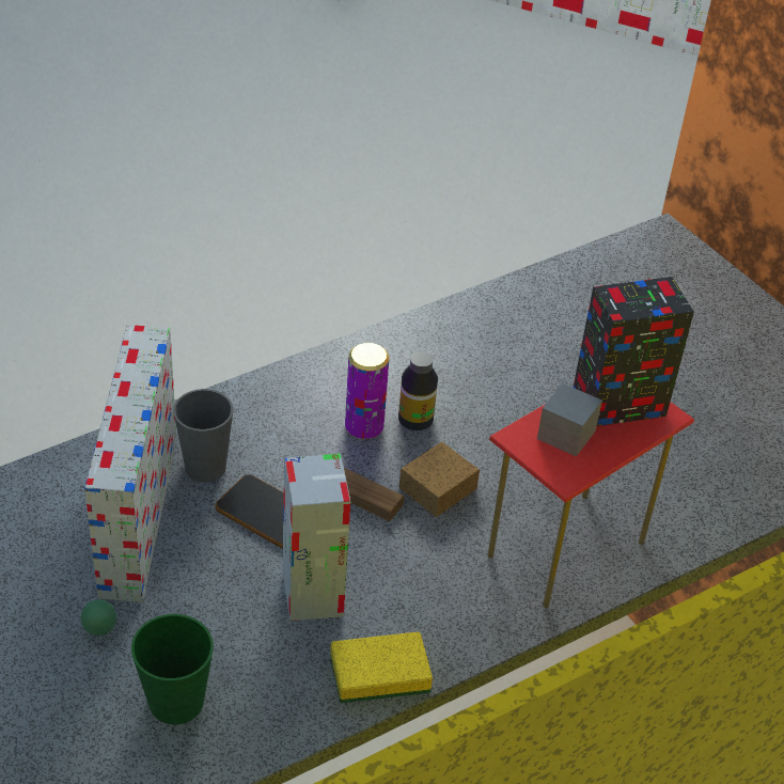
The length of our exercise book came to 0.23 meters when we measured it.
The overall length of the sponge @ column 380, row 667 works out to 0.11 meters.
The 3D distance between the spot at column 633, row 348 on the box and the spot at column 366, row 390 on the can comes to 0.41 meters.
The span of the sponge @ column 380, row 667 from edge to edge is 0.07 meters.
